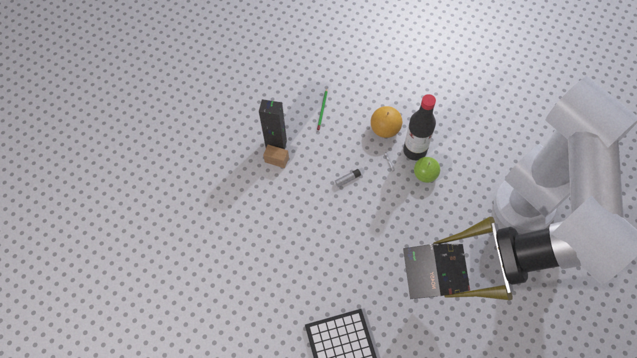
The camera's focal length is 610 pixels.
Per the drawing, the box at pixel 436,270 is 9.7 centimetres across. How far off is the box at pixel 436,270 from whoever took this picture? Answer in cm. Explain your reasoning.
True size = 9.7 cm (given)
Edges: (432, 243), (440, 296)
Size in pixels = √((440 − 432)² + (296 − 243)²) = 54 px
Depth = focal length × true size / size in pixels = 610 × 9.7 / 54 = 109.6 cm
